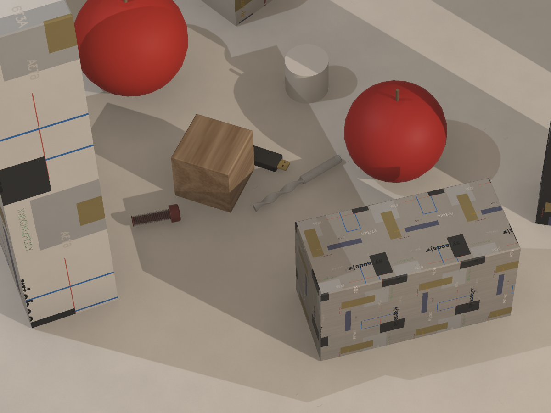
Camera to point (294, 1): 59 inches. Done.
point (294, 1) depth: 59 inches.
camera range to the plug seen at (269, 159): 54 inches.
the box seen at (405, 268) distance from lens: 48 inches.
